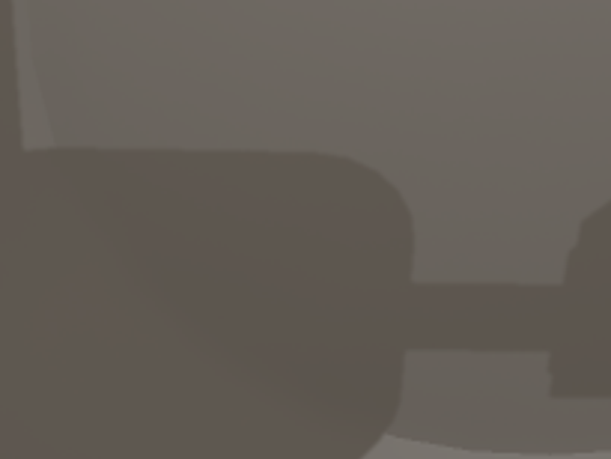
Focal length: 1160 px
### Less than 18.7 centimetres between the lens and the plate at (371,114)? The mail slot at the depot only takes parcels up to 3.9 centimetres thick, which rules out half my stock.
yes

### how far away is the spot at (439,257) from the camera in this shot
15.8 centimetres

